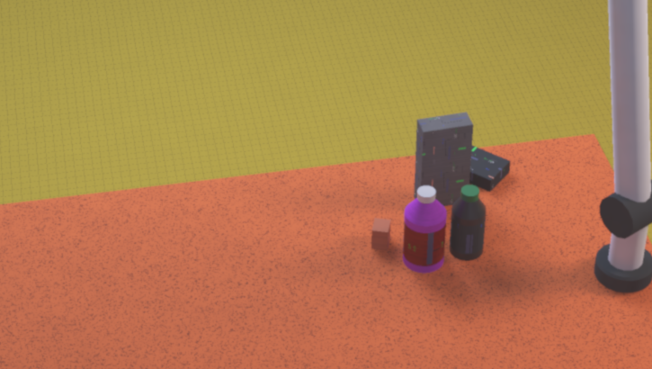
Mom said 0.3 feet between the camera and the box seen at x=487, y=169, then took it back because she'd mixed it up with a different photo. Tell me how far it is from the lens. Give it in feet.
Close to 9.5 feet.
